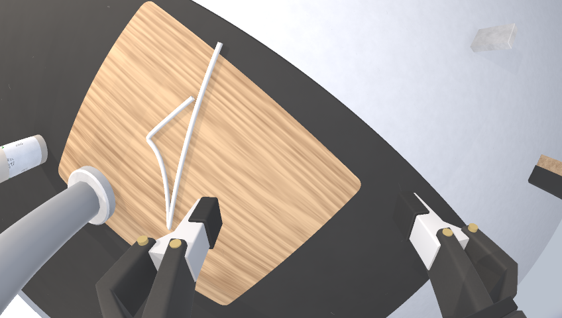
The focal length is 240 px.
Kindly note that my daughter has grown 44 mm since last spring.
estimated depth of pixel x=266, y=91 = 256 mm
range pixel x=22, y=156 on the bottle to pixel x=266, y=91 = 381 mm
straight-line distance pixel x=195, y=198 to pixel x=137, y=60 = 191 mm
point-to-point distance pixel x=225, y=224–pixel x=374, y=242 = 218 mm
